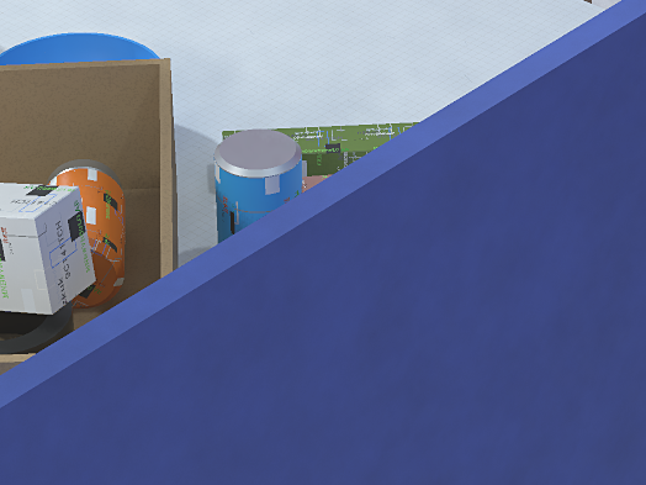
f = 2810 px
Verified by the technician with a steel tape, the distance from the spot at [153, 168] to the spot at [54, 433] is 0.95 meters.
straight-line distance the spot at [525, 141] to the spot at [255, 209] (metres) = 0.53
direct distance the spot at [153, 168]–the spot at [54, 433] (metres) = 0.95
